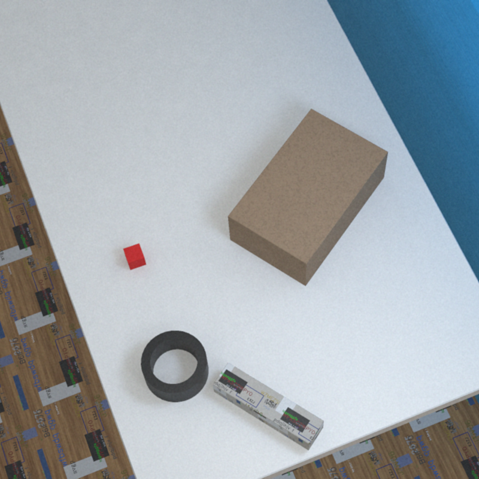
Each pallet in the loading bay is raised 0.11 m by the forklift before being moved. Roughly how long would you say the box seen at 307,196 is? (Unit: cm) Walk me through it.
Depth ≈ 195.3 cm
Endpoints: (261, 259), (352, 131)
Size in pixels = √((352 − 261)² + (259 − 131)²) = 157 px
Focal length ≈ 1140 px
Actual size = depth × size in pixels ÷ focal length = 195.3 × 157 ÷ 1140 = 26.9 cm
